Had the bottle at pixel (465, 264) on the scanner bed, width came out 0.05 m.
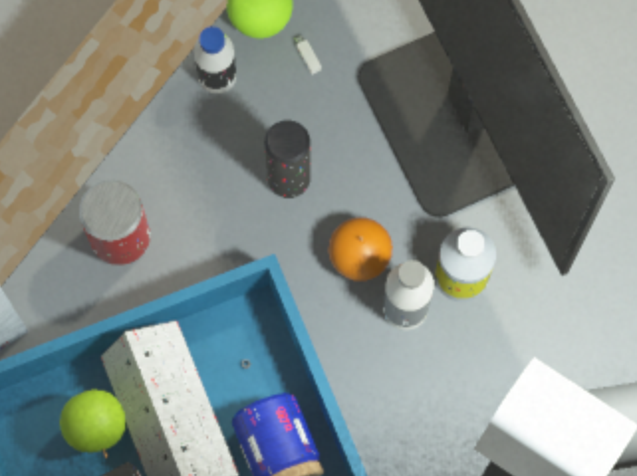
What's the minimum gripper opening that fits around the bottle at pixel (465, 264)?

0.05 m

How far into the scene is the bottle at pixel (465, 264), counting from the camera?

1.67 m

